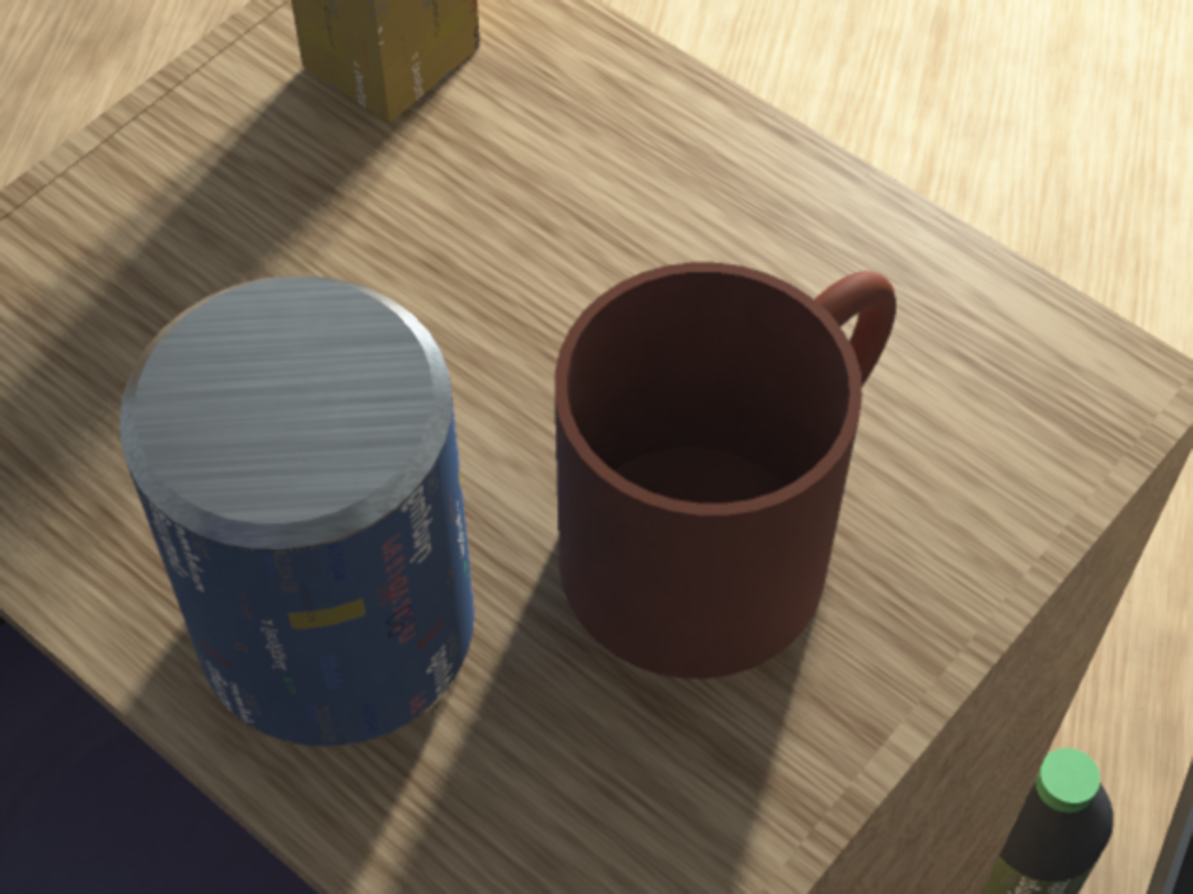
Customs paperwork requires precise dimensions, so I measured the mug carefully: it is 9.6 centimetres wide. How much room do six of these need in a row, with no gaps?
57.6 centimetres

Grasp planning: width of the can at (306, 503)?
About 9.6 centimetres

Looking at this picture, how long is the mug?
About 14.5 centimetres

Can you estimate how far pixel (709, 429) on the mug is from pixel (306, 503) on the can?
About 20.9 centimetres

